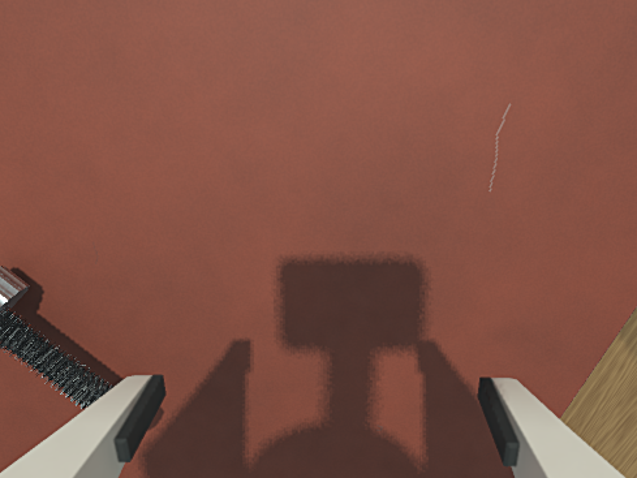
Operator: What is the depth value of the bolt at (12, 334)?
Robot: About 15.7 cm
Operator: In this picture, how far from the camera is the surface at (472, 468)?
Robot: About 19.4 cm
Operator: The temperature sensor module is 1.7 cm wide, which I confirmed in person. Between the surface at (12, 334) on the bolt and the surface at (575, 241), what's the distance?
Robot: About 18.4 cm
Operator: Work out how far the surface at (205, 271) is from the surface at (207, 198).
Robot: About 2.6 cm
